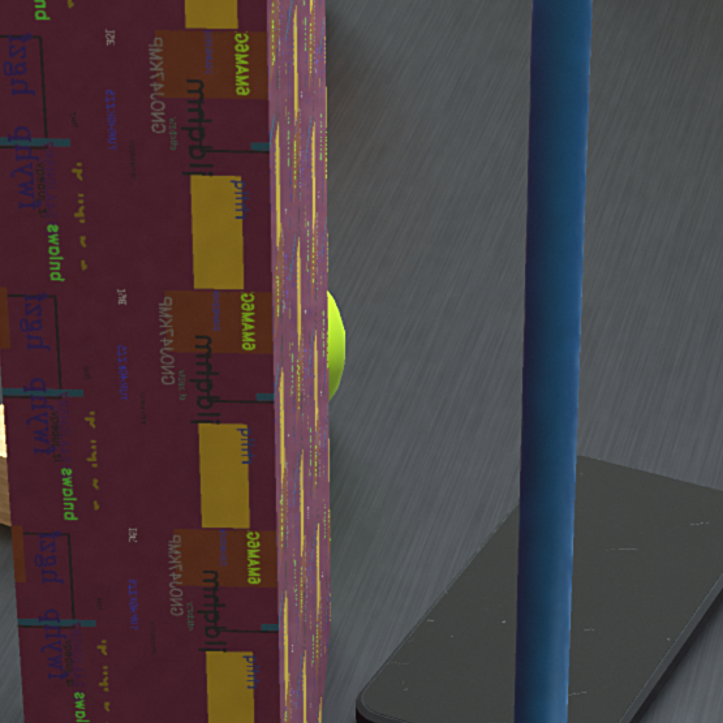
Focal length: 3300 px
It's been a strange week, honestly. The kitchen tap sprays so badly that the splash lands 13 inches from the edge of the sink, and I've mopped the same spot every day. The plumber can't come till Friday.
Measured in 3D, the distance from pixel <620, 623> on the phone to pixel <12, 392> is 11 inches.
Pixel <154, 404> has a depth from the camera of 26 inches.
